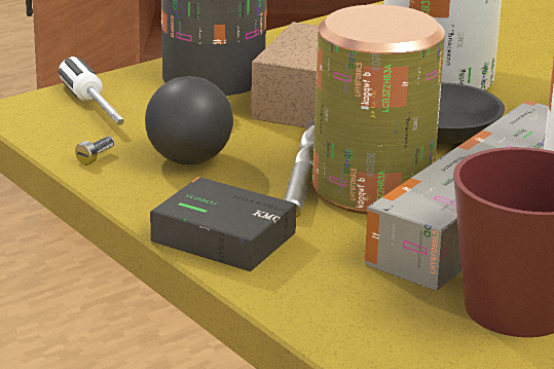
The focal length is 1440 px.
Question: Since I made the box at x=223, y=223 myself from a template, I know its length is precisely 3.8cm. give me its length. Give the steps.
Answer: Real size = 3.8 cm (from the question)
Answer: 3.8 cm
